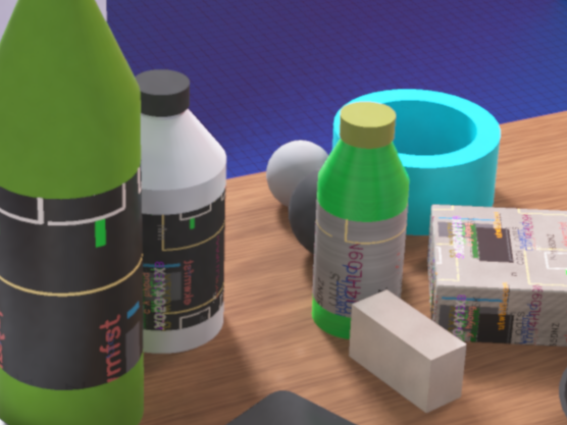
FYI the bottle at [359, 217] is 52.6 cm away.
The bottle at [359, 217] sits 52.6 cm from the camera.
